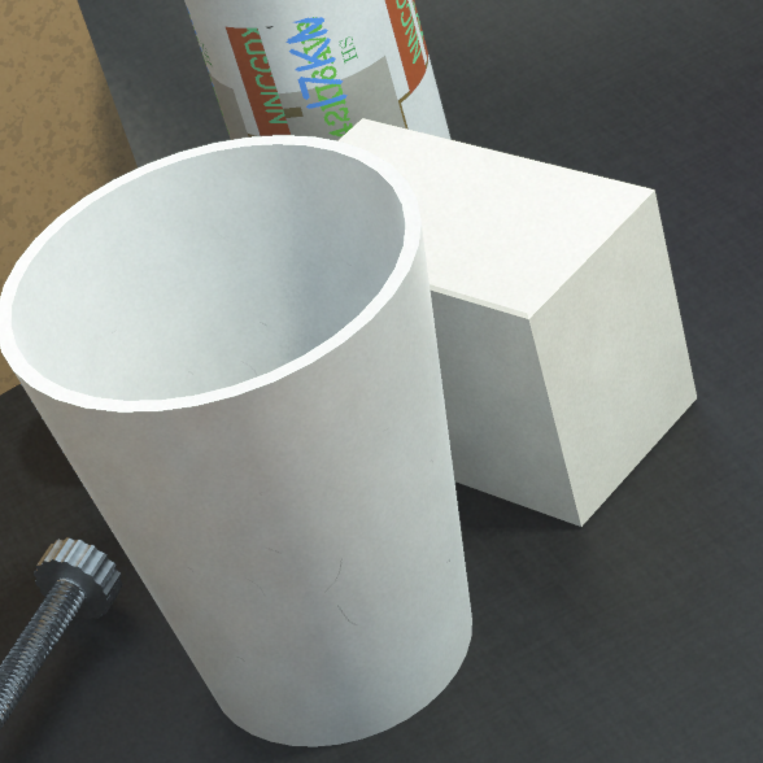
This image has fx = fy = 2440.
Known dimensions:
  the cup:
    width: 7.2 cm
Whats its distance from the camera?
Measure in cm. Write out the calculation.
True span: about 7.2 cm (as stated)
Opposite edges: (116, 537), (435, 341)
Apparent span = sqrt((435 - 116)^2 + (537 - 341)^2) = 374 px
Distance = focal length * true span / apparent span = 2440 * 7.2 / 374 = 47.0 cm
